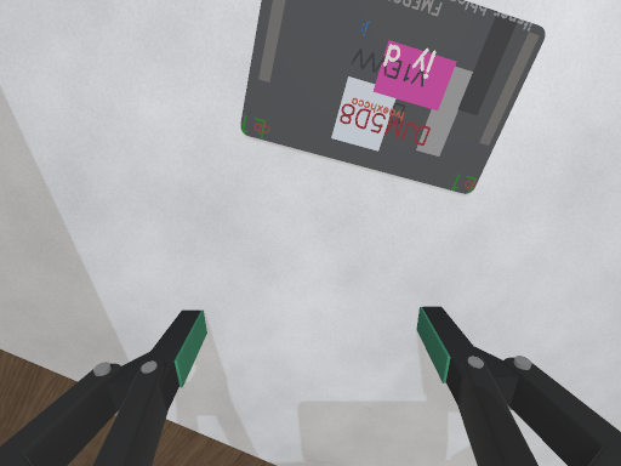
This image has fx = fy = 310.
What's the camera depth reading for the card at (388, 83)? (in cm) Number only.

10

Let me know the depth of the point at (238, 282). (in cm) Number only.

12.8

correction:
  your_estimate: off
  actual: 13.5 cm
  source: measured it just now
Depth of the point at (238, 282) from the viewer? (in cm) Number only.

13.5

